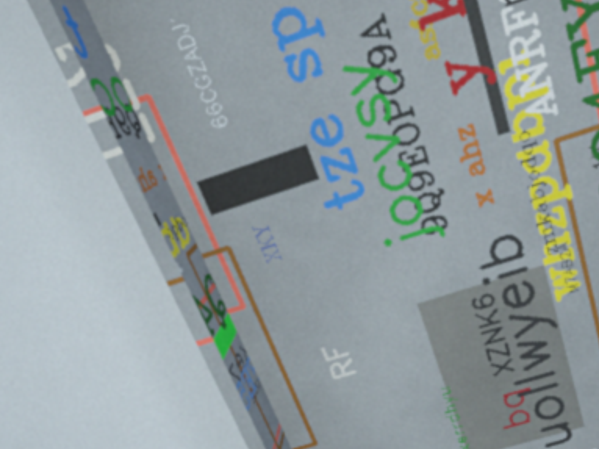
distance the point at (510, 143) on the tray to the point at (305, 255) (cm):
7.8
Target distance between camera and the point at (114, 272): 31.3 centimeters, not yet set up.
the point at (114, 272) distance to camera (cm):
20.5
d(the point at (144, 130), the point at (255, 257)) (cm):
5.4
